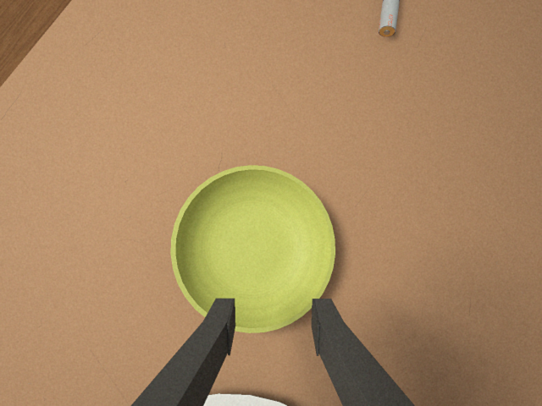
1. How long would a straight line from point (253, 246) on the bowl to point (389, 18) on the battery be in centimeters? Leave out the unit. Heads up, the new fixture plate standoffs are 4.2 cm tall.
22.3
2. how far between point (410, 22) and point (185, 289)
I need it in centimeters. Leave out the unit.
29.9
